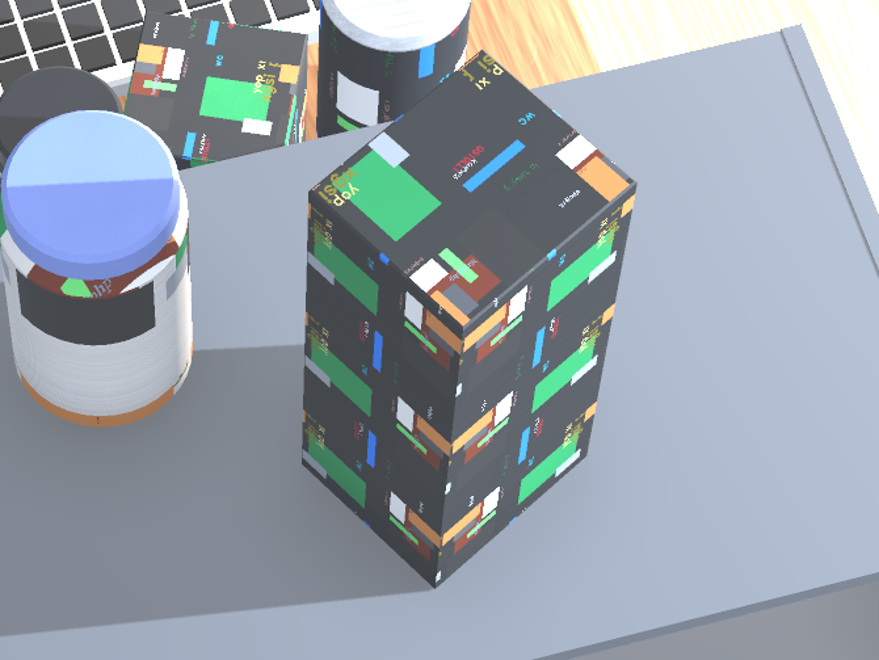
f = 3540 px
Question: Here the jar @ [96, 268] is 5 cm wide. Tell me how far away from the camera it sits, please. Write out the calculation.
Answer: Actual span = 5.0 cm (from the question)
Opposite edges: (5, 275), (189, 261)
Apparent span = sqrt((189 - 5)^2 + (275 - 261)^2) = 185 px
Distance from the camera = focal length * actual span / apparent span = 3540 * 5.0 / 185 = 95.7 cm
